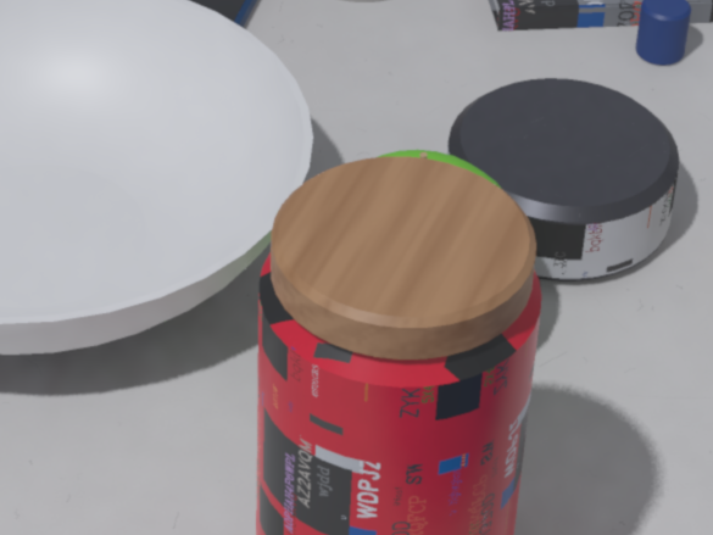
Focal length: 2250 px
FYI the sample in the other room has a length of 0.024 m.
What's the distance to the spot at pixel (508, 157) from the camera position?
Approx. 0.81 m.
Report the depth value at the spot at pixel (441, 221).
Approx. 0.607 m.
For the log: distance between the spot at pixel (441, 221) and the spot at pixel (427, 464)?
Approx. 0.066 m.
